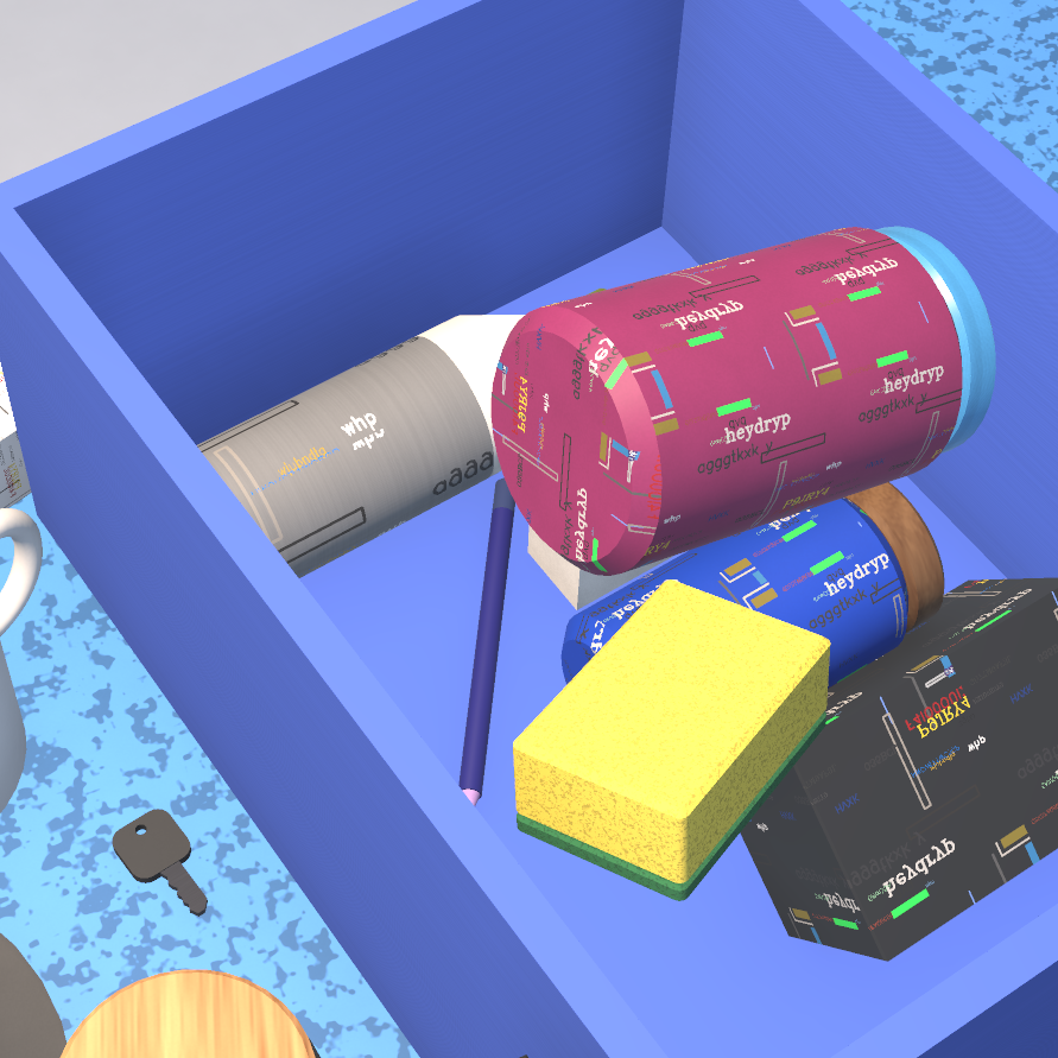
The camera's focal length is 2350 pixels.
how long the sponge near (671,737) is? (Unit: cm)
9.1
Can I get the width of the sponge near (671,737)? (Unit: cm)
6.4
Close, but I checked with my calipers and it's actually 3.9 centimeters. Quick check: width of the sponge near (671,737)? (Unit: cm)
3.9
